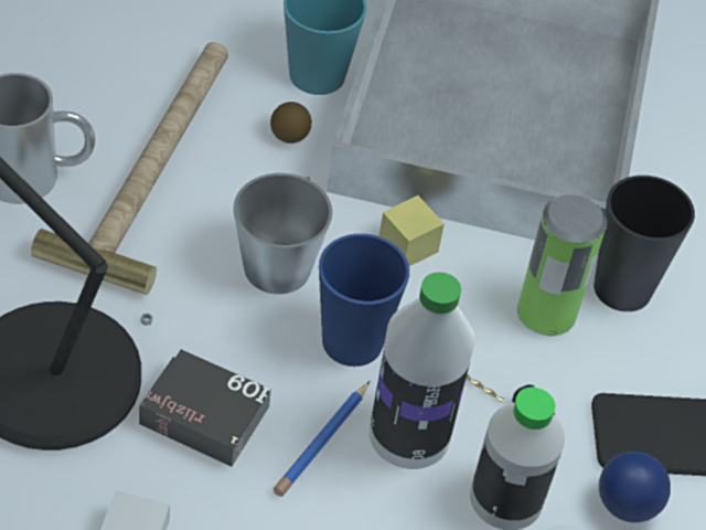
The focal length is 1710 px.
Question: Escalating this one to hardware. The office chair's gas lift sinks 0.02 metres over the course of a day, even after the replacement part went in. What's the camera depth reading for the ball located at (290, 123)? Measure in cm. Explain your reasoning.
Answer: Actual size ≈ 3.8 cm
Edge pixels: (270, 122), (311, 122)
Apparent size = 311 - 270 = 41 px
Depth = focal length × actual size / apparent size = 1710 × 3.8 / 41 = 158.5 cm
